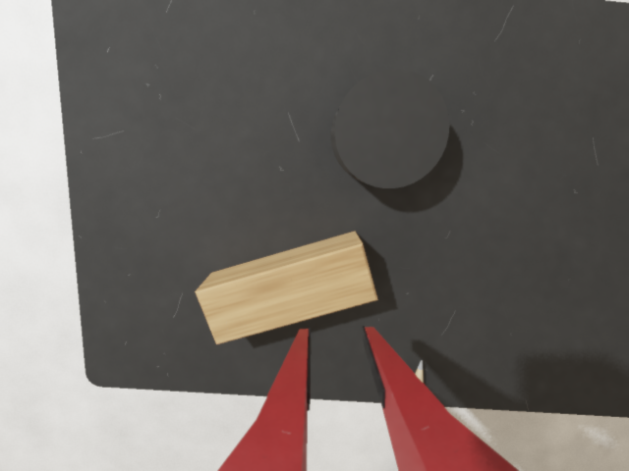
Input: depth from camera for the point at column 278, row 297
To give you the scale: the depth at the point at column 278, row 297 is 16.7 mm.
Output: That 16.7 mm doesn't fit this picture. I'd estimate 16.7 cm.
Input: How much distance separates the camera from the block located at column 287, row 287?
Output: Approximately 16.6 cm.
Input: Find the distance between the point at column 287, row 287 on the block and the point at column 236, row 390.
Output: It comes to 9.6 cm.
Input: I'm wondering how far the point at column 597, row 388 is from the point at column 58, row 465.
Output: About 36.6 cm.
